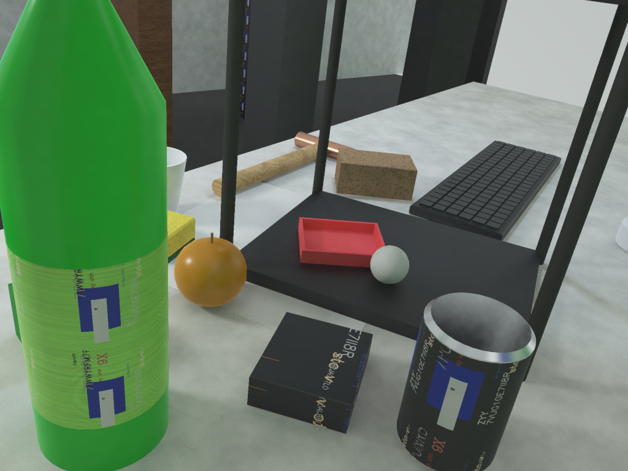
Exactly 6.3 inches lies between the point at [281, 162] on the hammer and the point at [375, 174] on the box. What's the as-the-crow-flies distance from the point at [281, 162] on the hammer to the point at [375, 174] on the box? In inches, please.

6.3

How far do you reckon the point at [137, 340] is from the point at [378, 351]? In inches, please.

10.6

